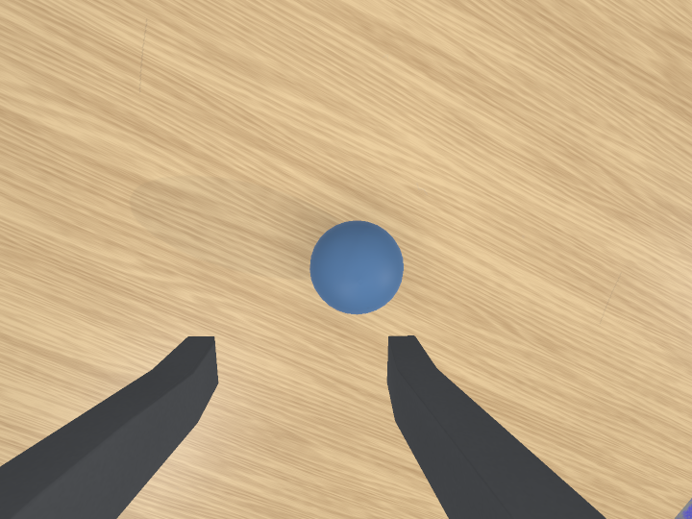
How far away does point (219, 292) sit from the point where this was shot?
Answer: 28.1 cm
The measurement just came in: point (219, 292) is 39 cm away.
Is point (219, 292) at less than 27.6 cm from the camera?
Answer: no
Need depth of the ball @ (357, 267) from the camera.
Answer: 30.9 cm
